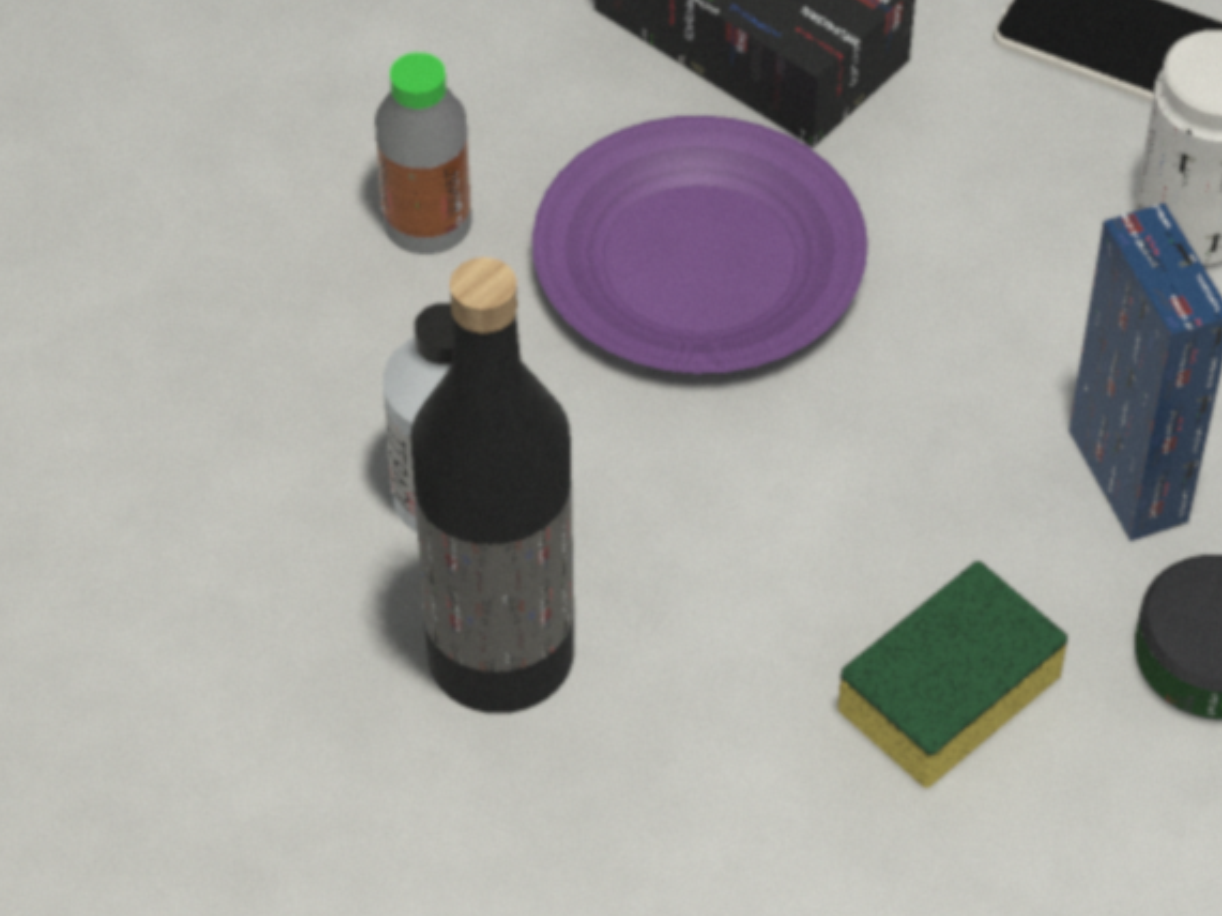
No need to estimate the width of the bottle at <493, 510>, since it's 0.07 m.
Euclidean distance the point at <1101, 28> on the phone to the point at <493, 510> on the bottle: 0.58 m.
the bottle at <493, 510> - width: 0.07 m.
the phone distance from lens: 1.99 m.
